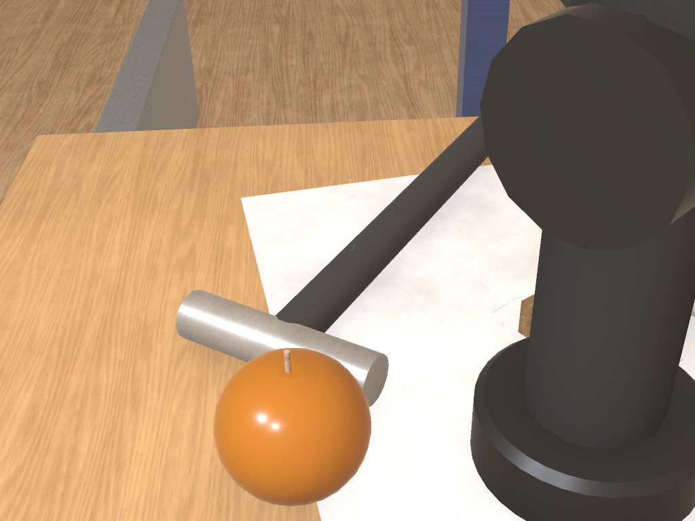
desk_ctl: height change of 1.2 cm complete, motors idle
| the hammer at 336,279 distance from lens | 47.6 cm. |
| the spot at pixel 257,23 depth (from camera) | 275.5 cm. |
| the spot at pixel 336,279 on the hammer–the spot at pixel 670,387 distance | 18.4 cm. |
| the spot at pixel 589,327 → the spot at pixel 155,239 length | 31.3 cm. |
